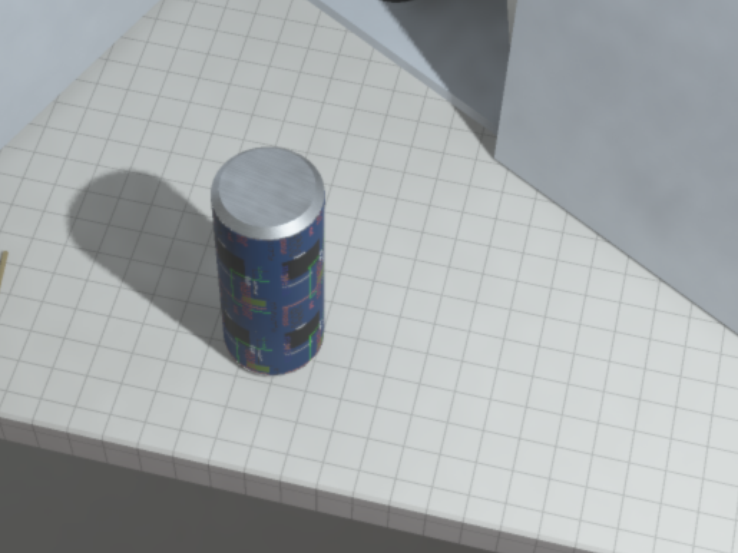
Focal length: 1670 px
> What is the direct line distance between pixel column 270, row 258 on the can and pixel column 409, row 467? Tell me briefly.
About 142 mm.
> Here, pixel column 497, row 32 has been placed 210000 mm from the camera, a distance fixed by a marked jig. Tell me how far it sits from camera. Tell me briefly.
Roughly 990 mm. The 210000 mm figure must have the wrong number or unit.
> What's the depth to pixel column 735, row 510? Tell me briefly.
Maybe 833 mm.
